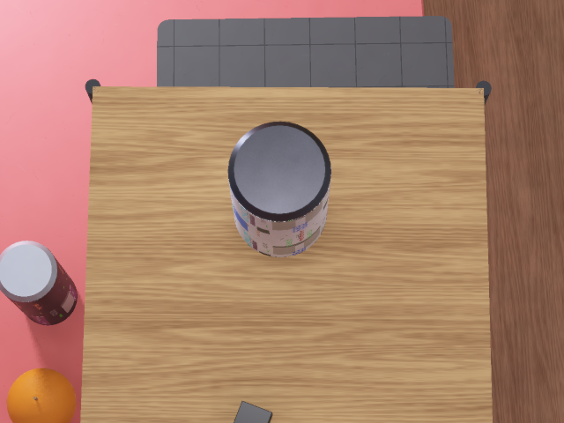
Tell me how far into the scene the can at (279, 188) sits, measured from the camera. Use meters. Somewhere near 0.947 m.
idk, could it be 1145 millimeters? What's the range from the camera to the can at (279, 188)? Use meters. Estimated at 0.947 m.
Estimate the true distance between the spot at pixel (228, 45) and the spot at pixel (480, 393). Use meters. ~0.537 m
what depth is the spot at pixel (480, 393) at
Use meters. It's about 1.039 m away.
